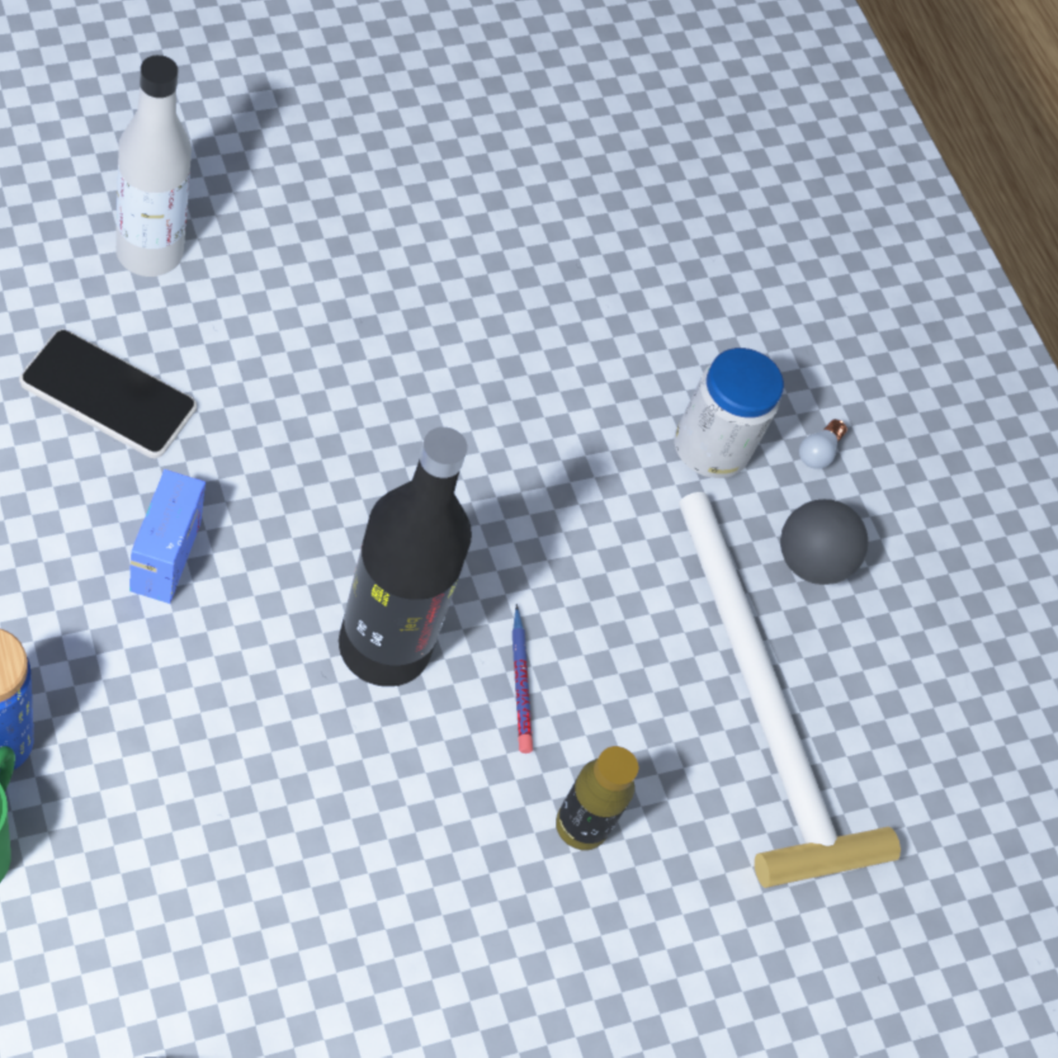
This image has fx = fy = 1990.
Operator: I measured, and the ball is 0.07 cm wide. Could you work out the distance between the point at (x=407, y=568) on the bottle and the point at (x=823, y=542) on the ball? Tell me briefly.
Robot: About 0.4 metres, straight-line.
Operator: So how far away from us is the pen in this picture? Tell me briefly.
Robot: 1.58 metres.
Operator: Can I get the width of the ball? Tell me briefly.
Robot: 0.07 cm can't be right. It looks like about 0.07 metres.
